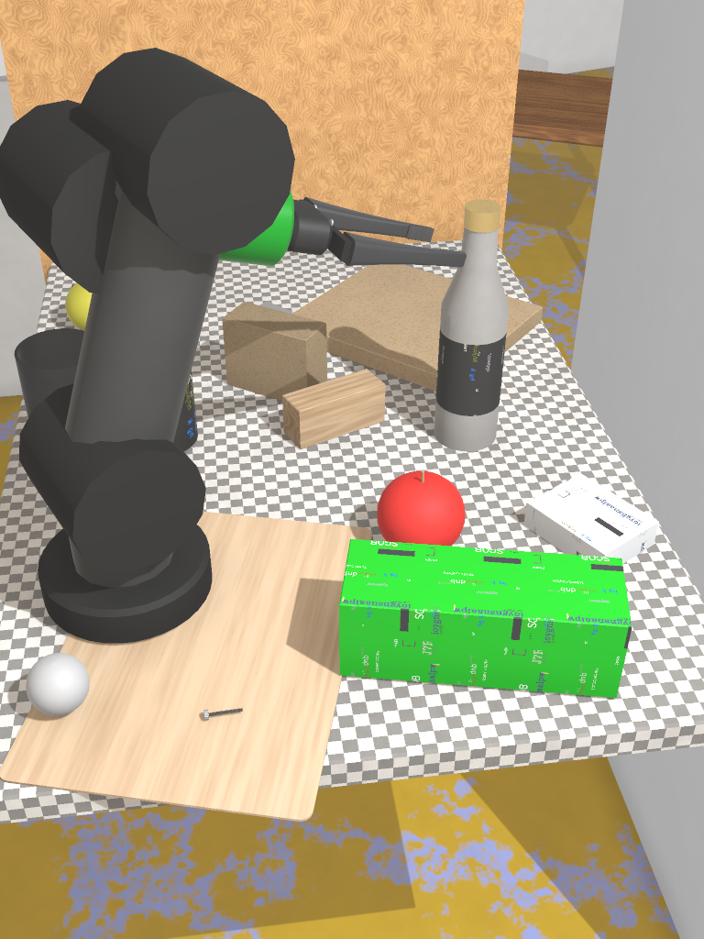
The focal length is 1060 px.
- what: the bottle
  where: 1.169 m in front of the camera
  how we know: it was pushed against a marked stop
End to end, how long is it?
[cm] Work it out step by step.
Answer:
Depth = 116.9 cm (your figure)
Edge pixels: (466, 451), (481, 199)
Span in the image = sqrt((481 - 466)**2 + (451 - 199)**2) = 252 px
Real span = depth * span in the image / focal length = 116.9 * 252 / 1060 = 27.8 cm
